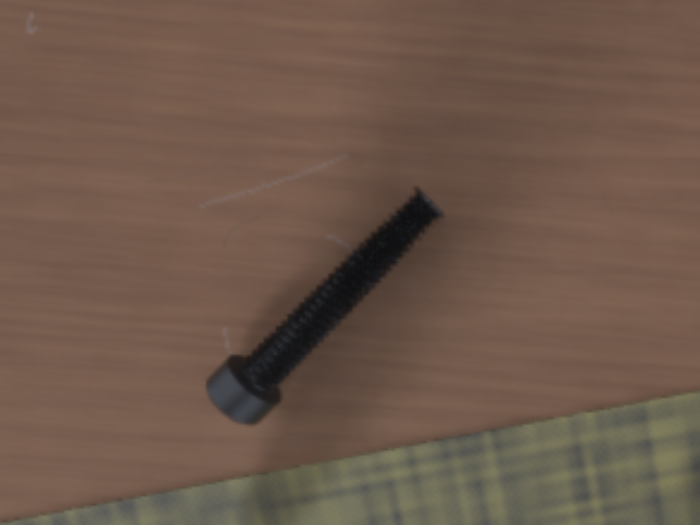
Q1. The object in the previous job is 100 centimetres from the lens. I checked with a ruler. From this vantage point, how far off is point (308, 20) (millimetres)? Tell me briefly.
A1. Measured from the camera, point (308, 20) is 113 millimetres away.

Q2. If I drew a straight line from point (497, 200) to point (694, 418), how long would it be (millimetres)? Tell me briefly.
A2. The segment joining point (497, 200) and point (694, 418) has a length of 57 millimetres.

